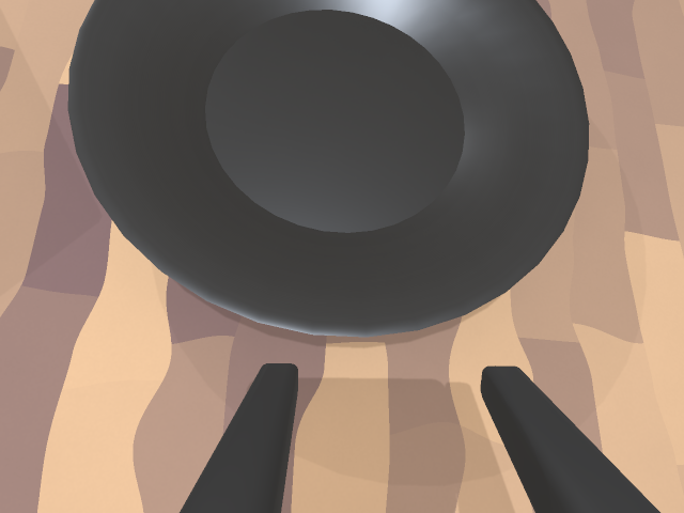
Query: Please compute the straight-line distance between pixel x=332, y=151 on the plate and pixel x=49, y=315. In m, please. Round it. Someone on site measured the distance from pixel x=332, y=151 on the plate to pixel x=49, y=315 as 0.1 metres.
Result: 0.1
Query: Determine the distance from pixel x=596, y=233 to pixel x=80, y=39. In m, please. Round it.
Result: 0.18
